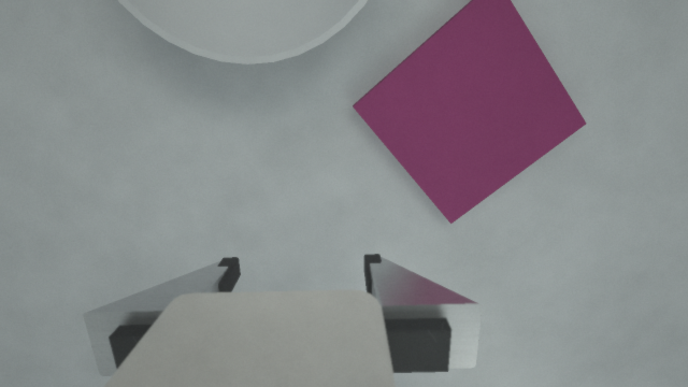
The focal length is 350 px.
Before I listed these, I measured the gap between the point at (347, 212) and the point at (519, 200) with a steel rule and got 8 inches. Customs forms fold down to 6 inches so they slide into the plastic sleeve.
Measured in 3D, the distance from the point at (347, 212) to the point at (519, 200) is 8 inches.
